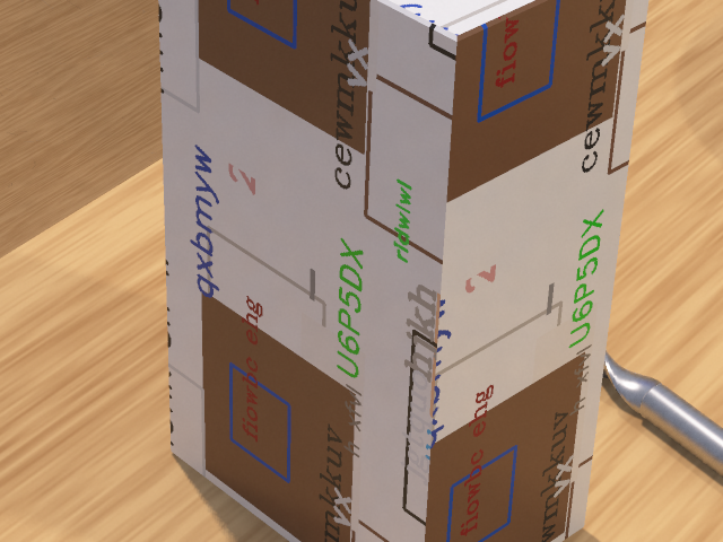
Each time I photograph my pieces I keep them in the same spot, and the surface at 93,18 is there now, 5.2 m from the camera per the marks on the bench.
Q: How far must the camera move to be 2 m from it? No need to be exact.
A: 3.2 m.
